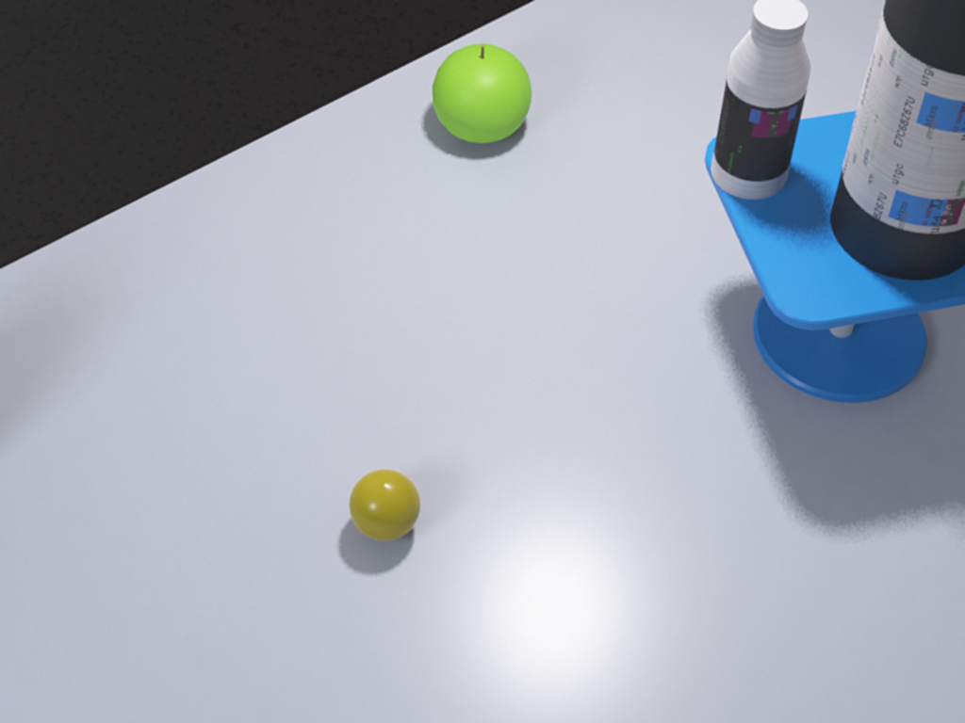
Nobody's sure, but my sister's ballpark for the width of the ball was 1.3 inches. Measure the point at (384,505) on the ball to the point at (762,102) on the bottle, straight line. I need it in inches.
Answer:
12.5 inches
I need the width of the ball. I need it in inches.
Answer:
1.6 inches
